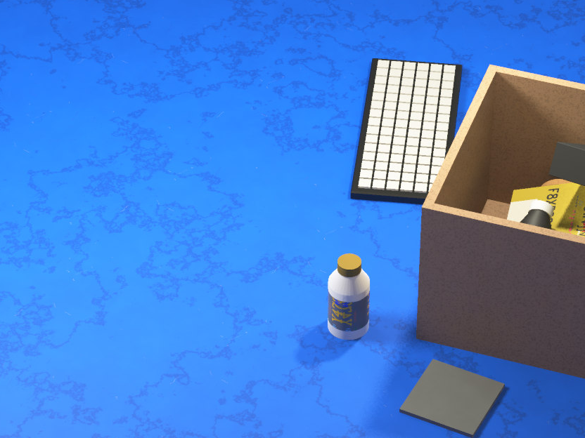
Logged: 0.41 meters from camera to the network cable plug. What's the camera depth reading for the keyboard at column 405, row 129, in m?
3.34 m.
